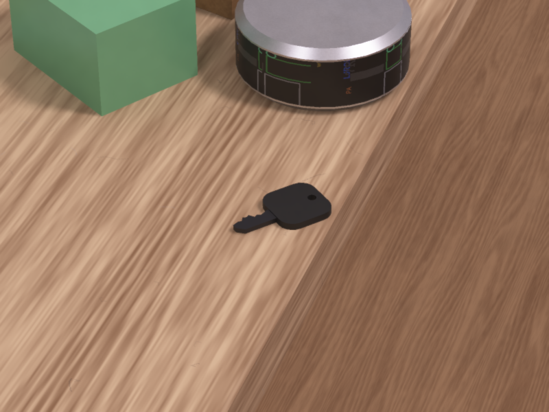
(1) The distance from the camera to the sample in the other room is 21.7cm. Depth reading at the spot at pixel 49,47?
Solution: 89cm.
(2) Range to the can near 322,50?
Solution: 85.6cm.
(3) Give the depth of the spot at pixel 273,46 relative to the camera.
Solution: 86.2cm.
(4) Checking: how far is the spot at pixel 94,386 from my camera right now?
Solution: 72.3cm.
